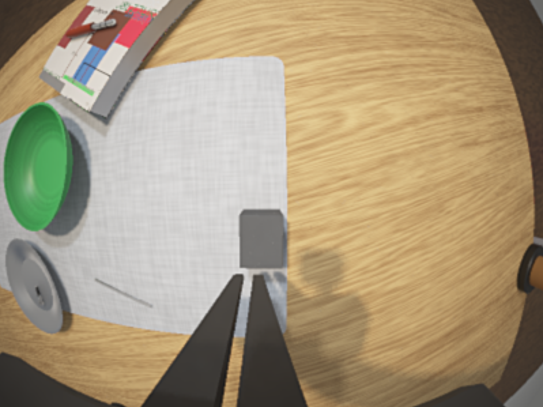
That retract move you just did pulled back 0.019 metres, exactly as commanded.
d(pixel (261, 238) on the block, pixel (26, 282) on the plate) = 0.369 metres
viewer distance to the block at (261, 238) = 0.171 metres
